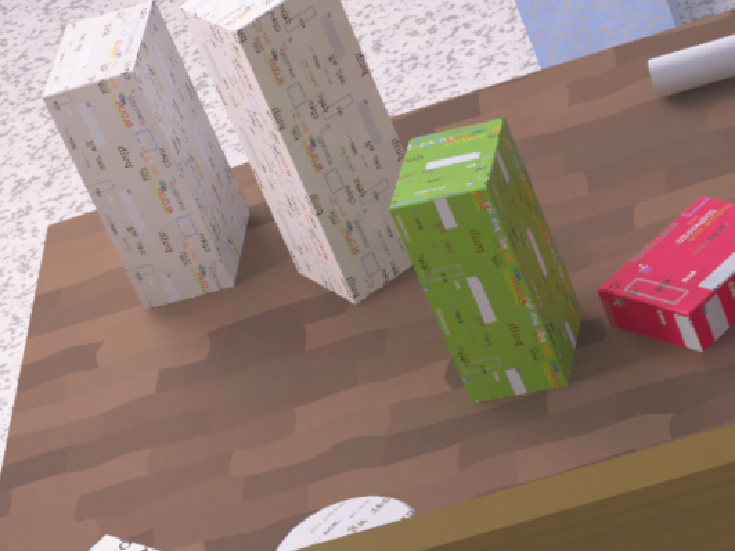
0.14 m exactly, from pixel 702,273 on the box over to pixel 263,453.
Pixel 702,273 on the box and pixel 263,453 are 0.14 m apart.
